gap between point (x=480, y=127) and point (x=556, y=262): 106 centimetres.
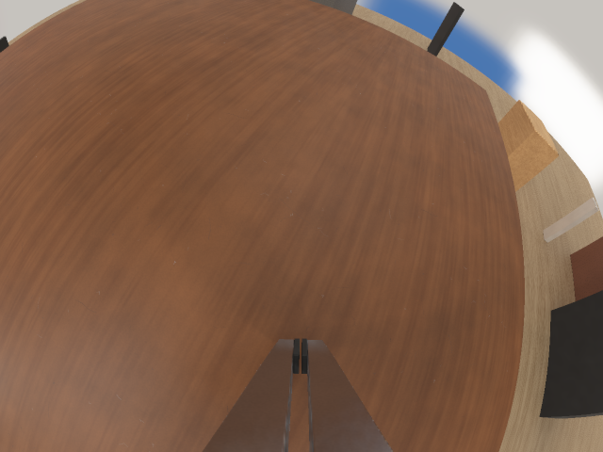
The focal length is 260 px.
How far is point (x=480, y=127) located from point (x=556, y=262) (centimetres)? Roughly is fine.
106 centimetres
